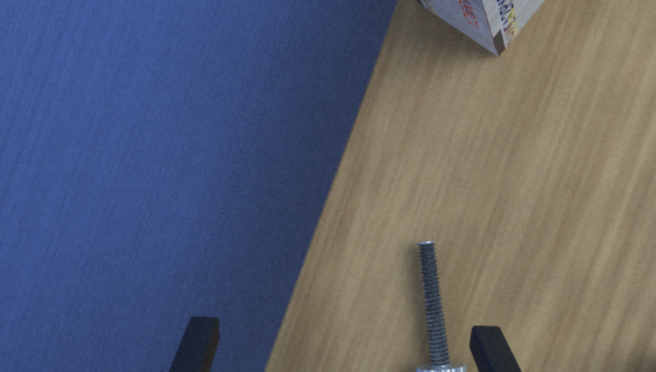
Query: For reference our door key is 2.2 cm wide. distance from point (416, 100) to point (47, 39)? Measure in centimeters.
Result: 25.8
